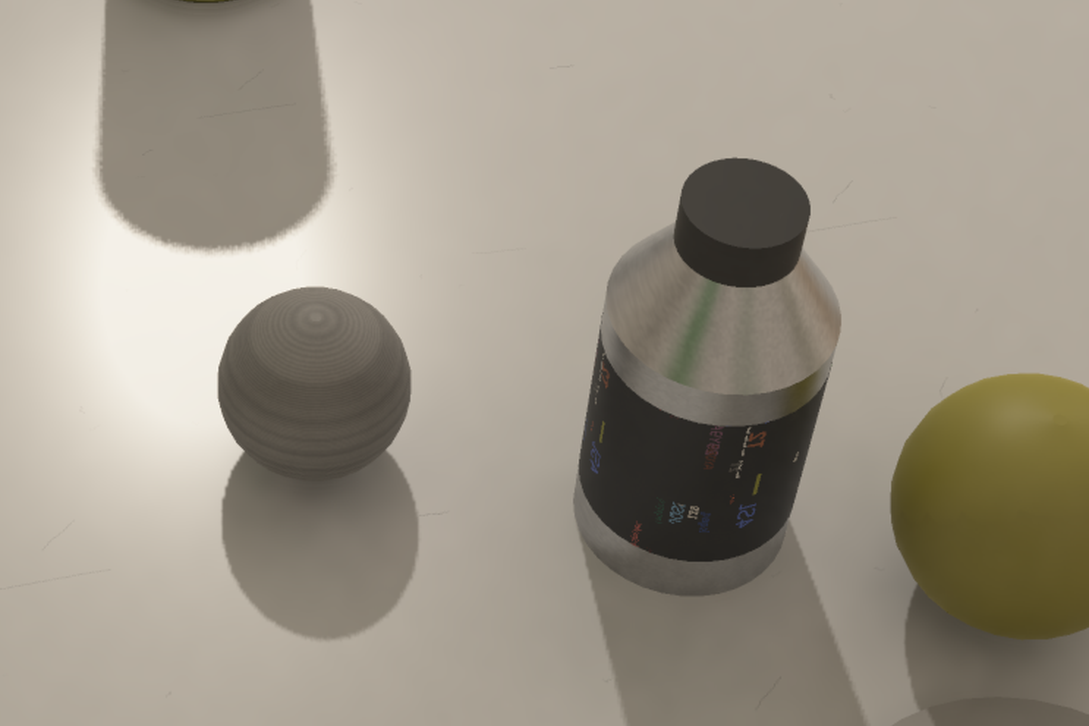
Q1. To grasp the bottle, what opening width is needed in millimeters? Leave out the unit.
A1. 55

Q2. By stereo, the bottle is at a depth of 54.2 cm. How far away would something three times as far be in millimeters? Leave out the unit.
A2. 1626

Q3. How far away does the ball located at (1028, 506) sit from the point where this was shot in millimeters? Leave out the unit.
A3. 549

